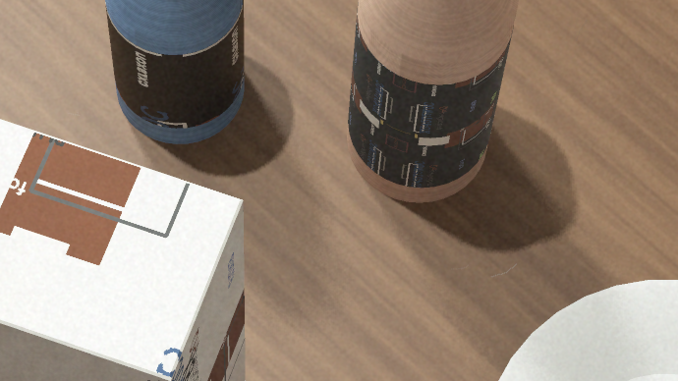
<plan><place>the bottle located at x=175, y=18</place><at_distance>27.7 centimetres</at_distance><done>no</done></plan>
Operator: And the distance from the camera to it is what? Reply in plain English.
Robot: Along the camera's viewing axis, the bottle located at x=175, y=18 is 84.5 centimetres out.
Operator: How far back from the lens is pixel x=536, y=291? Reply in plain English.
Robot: The depth of pixel x=536, y=291 is 91.5 centimetres.
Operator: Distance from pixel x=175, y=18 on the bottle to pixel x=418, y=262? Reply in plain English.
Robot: The vector from pixel x=175, y=18 on the bottle to pixel x=418, y=262 has a length of 14.6 centimetres.
